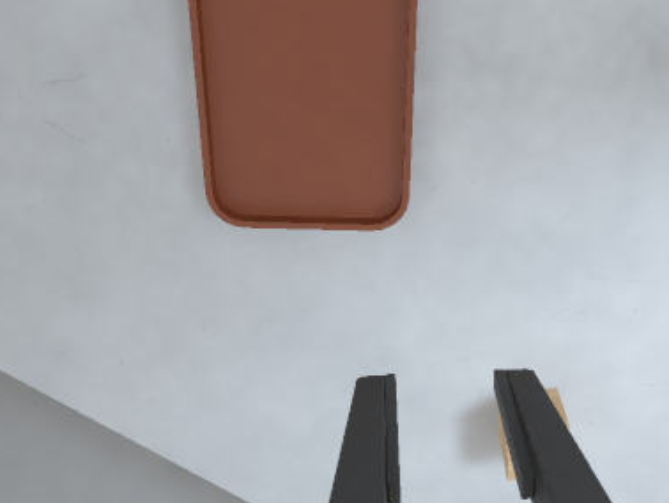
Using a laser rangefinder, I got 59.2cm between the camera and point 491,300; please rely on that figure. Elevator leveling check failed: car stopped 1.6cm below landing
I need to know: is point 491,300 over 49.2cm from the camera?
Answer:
Yes
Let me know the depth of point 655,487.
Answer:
~67.2cm
